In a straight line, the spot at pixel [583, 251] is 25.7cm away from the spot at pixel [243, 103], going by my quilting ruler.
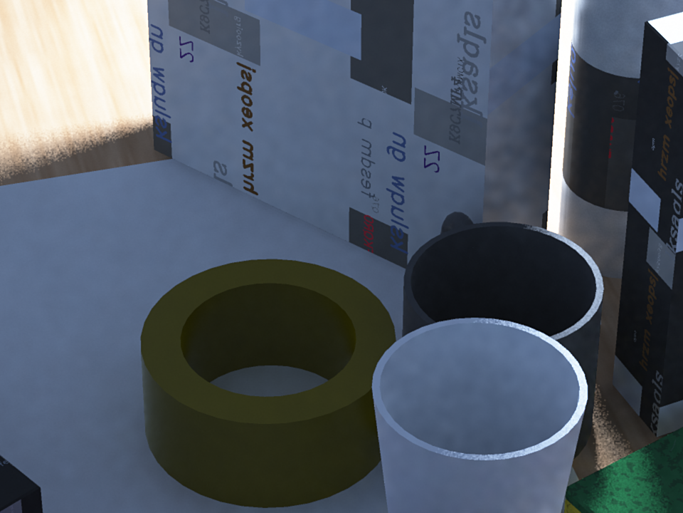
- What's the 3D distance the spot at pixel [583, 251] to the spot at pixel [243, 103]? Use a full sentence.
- The vector from the spot at pixel [583, 251] to the spot at pixel [243, 103] has a length of 25.7cm.
